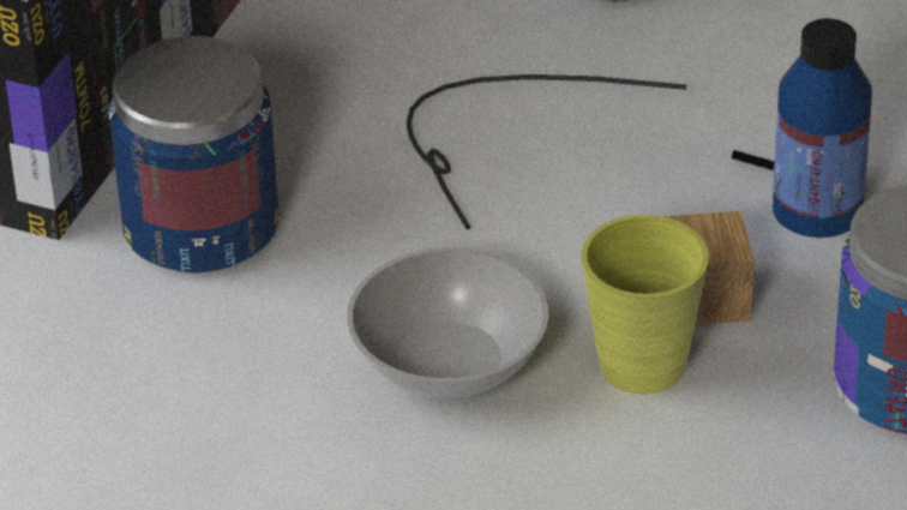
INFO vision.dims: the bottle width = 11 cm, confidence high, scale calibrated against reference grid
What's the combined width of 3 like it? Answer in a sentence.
Going by the figure you gave, it's 33 cm.
